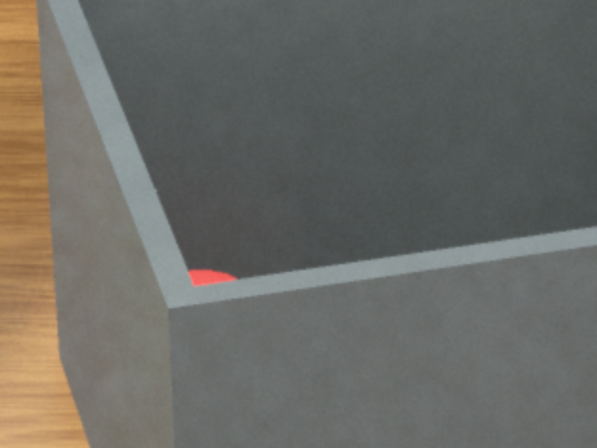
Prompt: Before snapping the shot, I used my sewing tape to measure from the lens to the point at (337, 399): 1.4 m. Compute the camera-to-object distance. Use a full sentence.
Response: The distance from the camera to the point at (337, 399) is 1.4 m.

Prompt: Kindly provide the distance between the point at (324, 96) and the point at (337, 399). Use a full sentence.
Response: Going straight from the point at (324, 96) to the point at (337, 399) covers 0.3 m.

